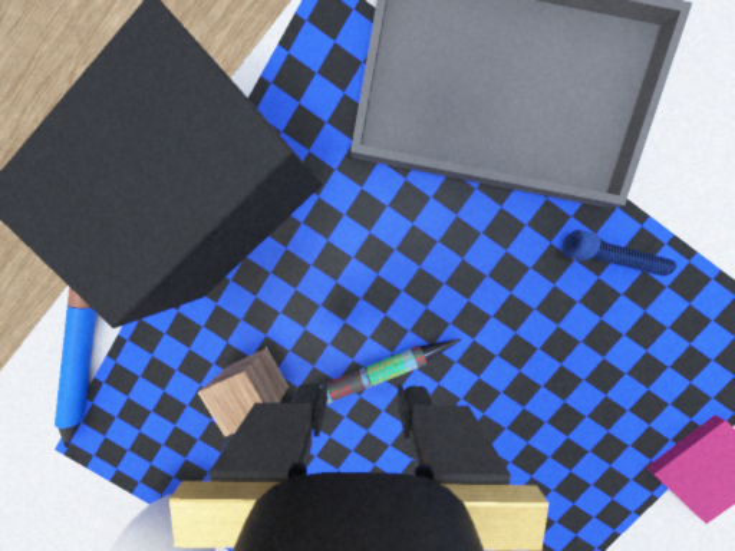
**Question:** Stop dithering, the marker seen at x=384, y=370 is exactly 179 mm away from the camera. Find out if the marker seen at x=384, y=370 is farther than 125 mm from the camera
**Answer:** yes

